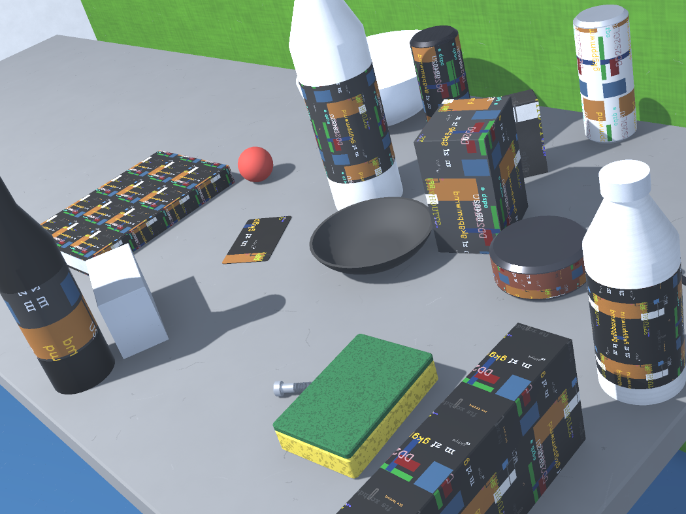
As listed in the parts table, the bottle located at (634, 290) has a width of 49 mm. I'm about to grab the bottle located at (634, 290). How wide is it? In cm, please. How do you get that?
Actual size ≈ 4.9 cm (from the question)
Answer: 4.9 cm
